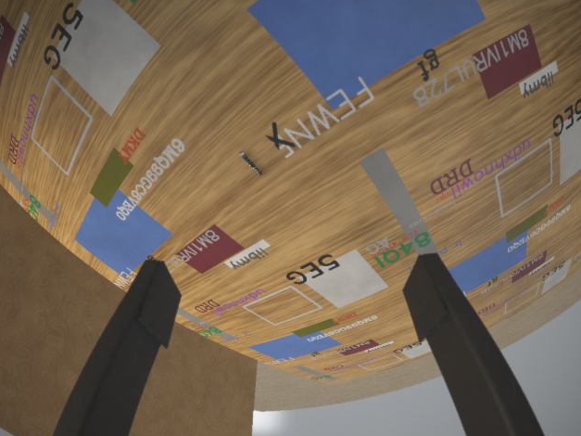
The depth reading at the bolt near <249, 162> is 0.164 metres.
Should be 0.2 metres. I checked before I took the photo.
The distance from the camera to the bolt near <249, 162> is 0.2 metres.
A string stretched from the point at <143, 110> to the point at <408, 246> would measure 0.286 metres.
